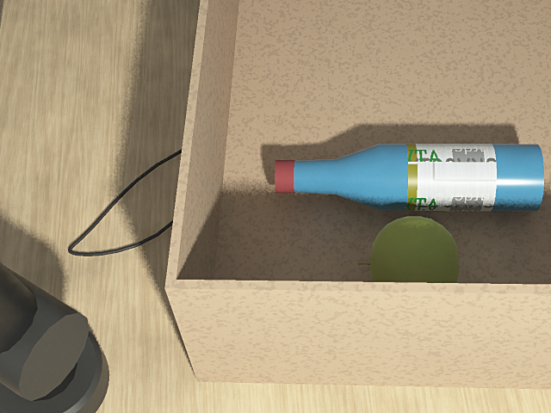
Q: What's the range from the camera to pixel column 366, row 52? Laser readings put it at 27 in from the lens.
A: 27 in.
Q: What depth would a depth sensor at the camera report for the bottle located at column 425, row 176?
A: 22.4 in.
